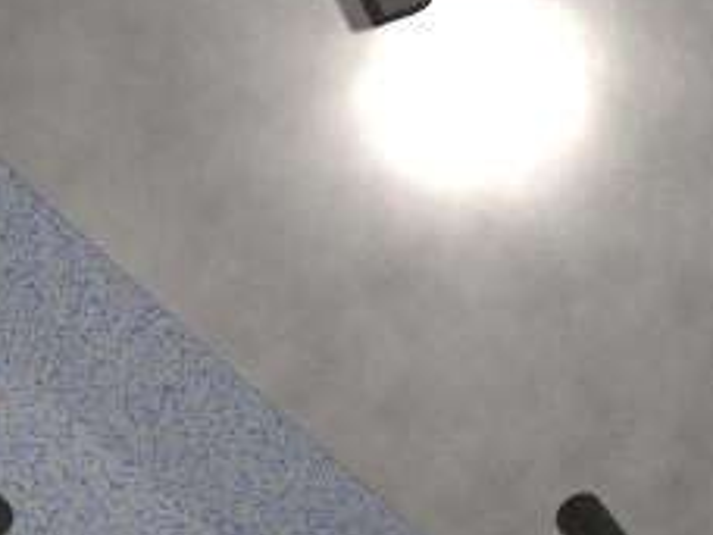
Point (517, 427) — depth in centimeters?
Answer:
38.5 centimeters
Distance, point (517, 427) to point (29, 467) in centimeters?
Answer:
124.6 centimeters
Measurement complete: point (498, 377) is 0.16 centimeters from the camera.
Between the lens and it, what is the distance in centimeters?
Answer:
It looks closer to 37.6 centimeters, so I'd double-check that 0.16 centimeters.
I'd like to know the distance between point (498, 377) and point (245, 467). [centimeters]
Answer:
103.9 centimeters
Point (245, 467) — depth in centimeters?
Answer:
128.2 centimeters
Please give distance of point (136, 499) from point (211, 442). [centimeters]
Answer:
24 centimeters
